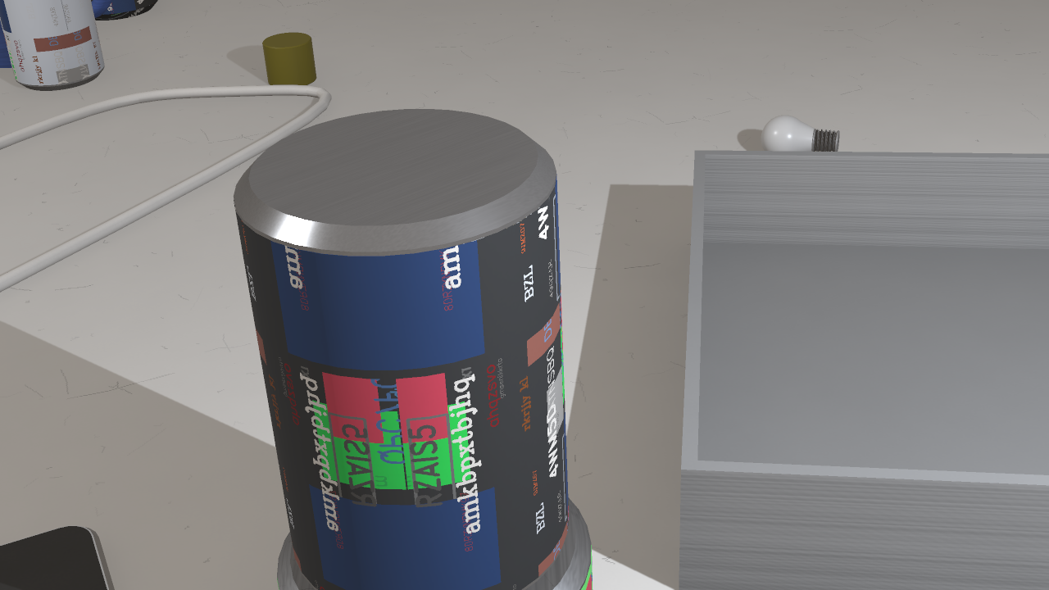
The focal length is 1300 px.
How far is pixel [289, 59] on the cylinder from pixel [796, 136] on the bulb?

Approx. 30.4cm.

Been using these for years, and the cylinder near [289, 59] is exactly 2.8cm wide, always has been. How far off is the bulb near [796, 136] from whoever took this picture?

Approx. 62.7cm.

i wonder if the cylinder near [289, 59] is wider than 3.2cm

No.

